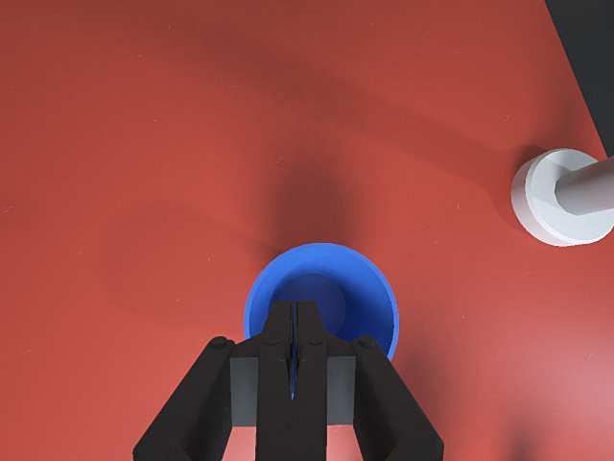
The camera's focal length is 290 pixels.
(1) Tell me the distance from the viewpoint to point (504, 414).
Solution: The depth is 0.246 m.
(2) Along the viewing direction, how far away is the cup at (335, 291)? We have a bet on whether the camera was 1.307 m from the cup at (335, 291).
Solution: Approximately 0.249 m.
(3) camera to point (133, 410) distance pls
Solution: Depth: 0.227 m.
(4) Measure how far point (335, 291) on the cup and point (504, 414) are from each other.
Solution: 0.174 m or so.
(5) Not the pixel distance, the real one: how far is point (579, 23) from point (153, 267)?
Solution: Straight line: 1.957 m.
